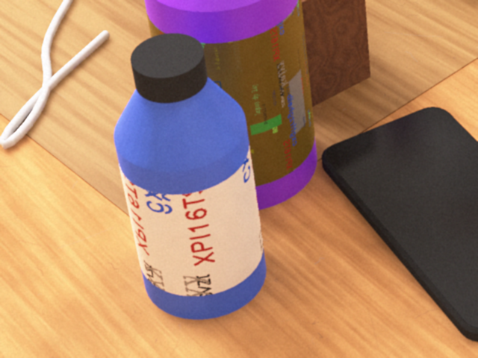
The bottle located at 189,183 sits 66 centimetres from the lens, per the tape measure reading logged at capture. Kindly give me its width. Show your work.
Distance from the camera ≈ 66.0 cm (from the question)
Edges: (124, 188), (252, 163)
Size in the image = √((252 − 124)² + (188 − 163)²) = 130 px
Focal length ≈ 1590 px
True size = distance from the camera × size in the image / focal length = 66.0 × 130 / 1590 = 5.4 cm
